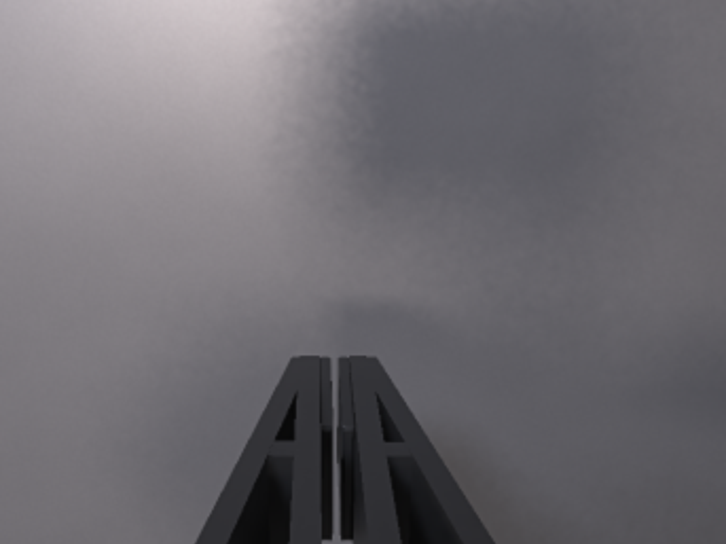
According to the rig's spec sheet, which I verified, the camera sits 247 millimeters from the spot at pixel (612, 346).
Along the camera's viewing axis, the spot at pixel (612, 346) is 247 millimeters out.
